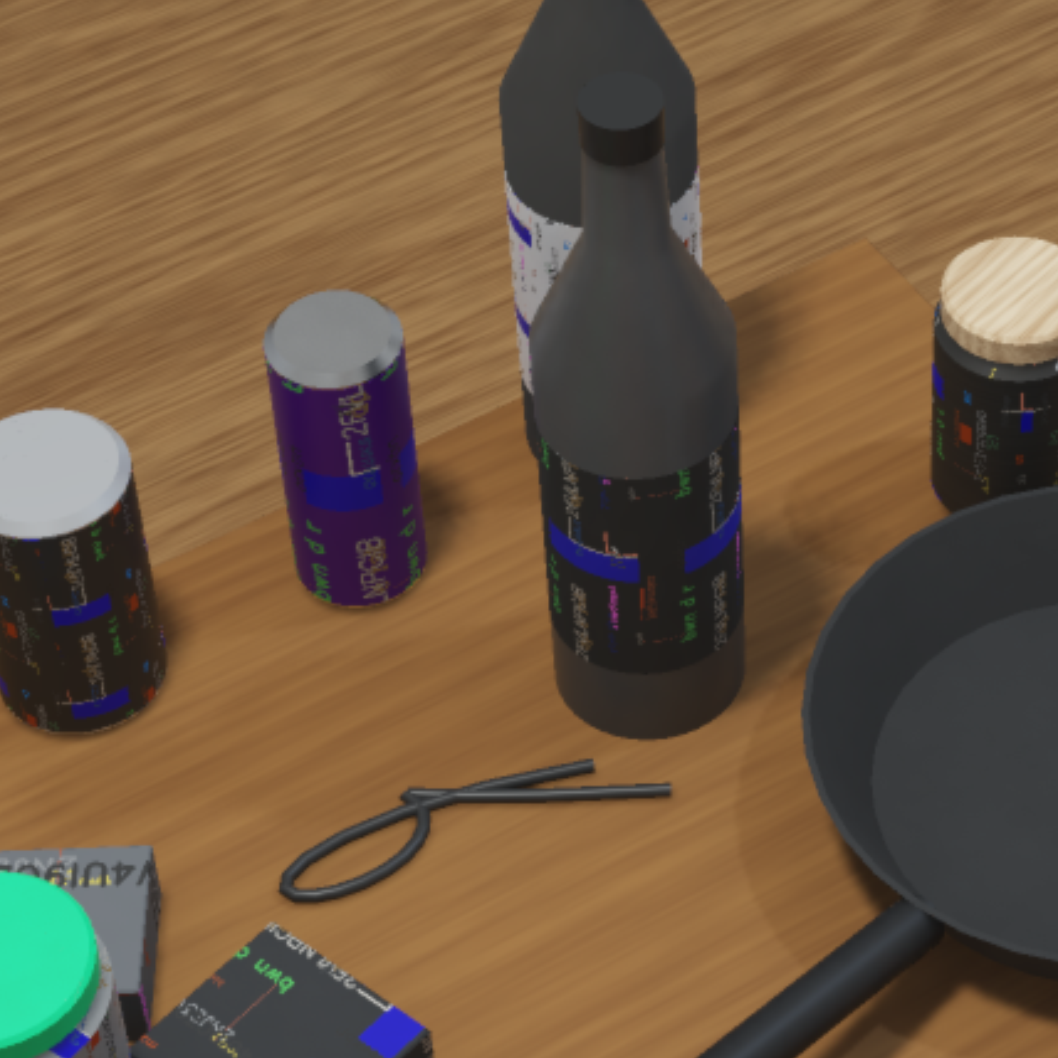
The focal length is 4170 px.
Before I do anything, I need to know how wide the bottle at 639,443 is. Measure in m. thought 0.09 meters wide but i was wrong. 0.07 meters
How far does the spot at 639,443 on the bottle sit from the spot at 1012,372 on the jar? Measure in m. 0.19 meters
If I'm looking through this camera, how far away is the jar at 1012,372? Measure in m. 1.64 meters
